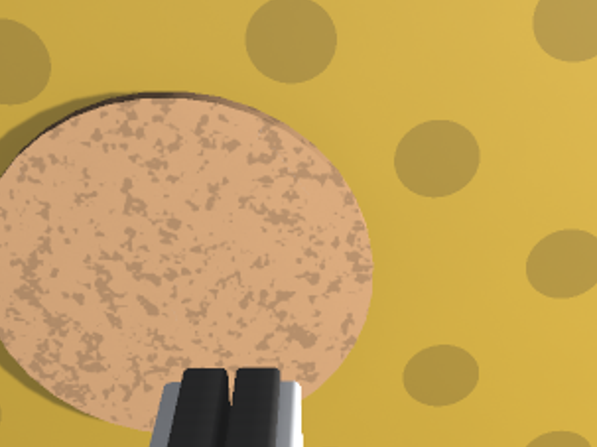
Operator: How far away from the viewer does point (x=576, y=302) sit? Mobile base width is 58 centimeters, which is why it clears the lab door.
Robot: Around 23.7 centimeters.
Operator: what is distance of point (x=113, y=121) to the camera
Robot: Around 20.8 centimeters.
